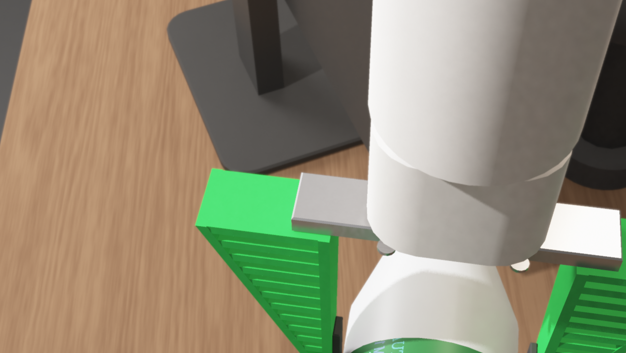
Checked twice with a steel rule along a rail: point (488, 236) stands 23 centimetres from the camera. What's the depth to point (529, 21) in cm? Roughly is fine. 17 centimetres
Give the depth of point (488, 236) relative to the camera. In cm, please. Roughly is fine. 23 centimetres
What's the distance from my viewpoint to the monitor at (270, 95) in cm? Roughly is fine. 86 centimetres
